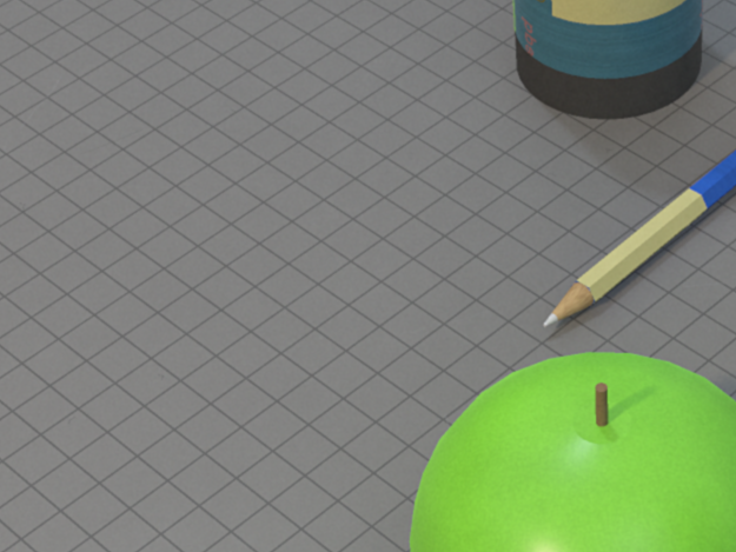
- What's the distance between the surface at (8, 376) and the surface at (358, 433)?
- 94 millimeters
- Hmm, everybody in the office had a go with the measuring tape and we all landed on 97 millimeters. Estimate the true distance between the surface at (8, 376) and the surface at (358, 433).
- 97 millimeters
